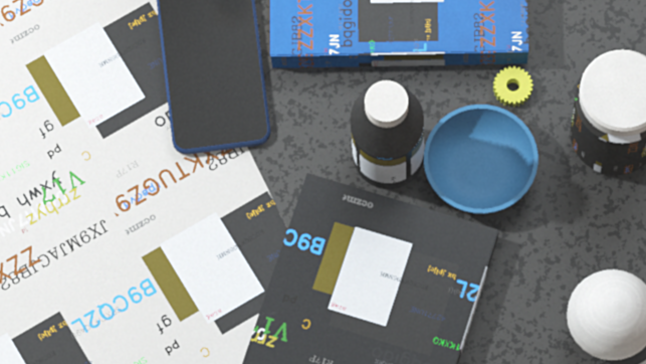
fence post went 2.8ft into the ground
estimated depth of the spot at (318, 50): 7ft
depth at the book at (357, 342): 6ft
